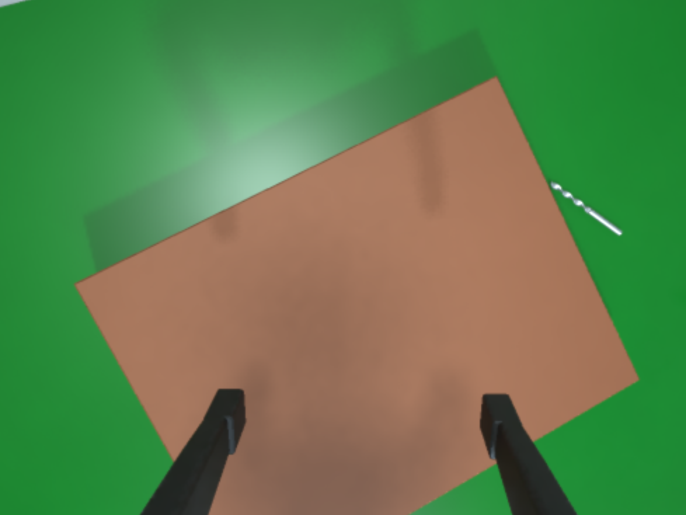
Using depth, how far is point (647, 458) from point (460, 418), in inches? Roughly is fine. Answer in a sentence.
It comes to 5 in.
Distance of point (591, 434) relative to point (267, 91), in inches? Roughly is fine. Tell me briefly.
Roughly 10 in in a straight line.
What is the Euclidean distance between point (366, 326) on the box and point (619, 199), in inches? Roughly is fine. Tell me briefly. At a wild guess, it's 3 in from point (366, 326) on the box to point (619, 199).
Estimated: 6 in.
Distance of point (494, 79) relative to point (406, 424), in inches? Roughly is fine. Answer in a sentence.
They're about 7 in apart.
